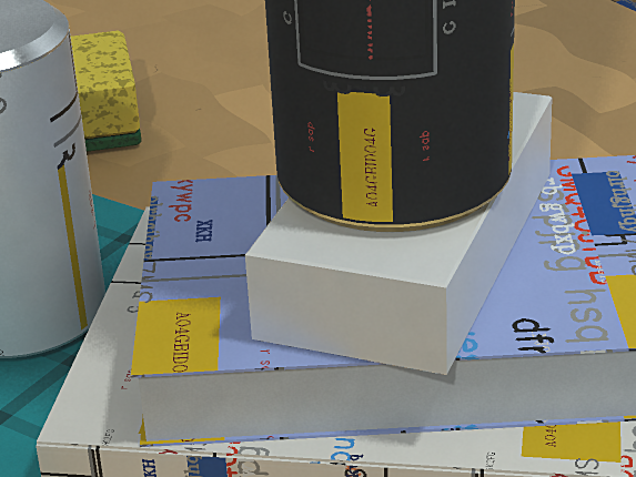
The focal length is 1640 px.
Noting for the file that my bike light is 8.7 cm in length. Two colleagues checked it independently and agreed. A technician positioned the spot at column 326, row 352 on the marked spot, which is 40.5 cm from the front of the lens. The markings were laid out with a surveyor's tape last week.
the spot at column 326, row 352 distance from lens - 40.5 cm.
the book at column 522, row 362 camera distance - 40.5 cm.
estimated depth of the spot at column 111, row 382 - 43.8 cm.
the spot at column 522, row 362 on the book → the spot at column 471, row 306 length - 1.9 cm.
